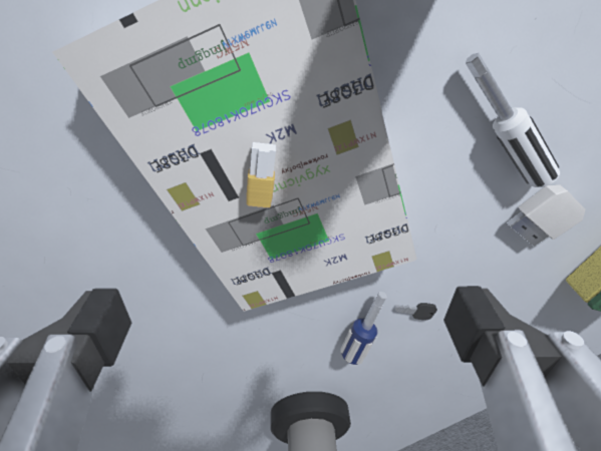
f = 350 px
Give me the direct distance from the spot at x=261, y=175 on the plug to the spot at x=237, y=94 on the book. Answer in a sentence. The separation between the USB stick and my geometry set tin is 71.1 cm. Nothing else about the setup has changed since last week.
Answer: Measured point to point, the spot at x=261, y=175 on the plug and the spot at x=237, y=94 on the book are 3.9 cm apart.
